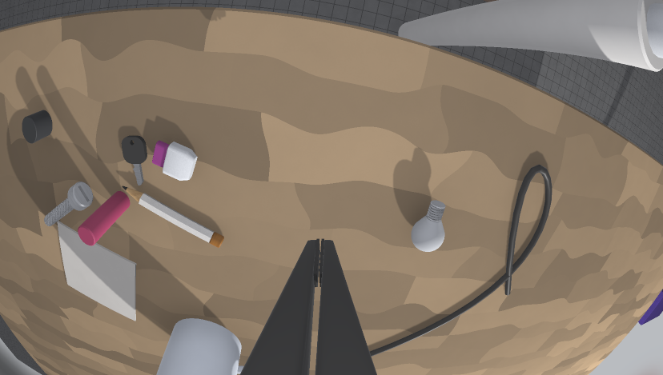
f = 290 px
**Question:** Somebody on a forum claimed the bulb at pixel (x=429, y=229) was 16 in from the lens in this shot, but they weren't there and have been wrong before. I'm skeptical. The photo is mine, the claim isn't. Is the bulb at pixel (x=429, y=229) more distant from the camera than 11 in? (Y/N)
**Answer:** N.

